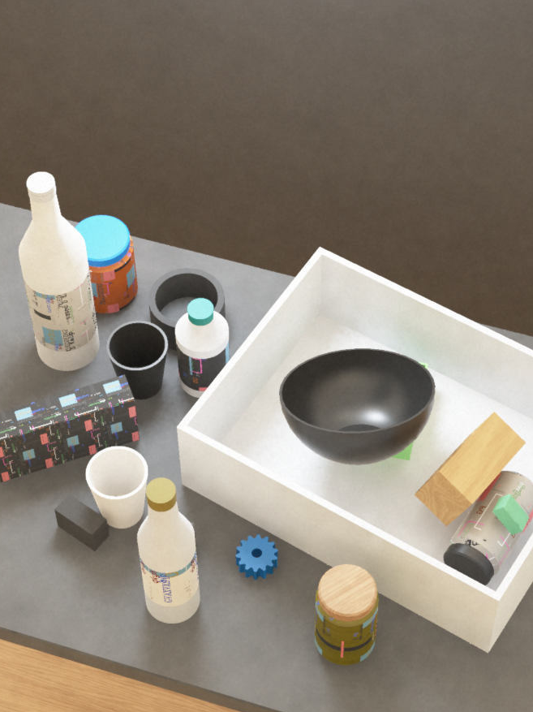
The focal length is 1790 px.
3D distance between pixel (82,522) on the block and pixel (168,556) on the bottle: 0.18 m
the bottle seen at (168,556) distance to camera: 1.84 m
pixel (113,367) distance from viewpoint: 2.16 m
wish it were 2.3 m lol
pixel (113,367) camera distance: 2.16 m
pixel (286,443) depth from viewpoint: 2.09 m
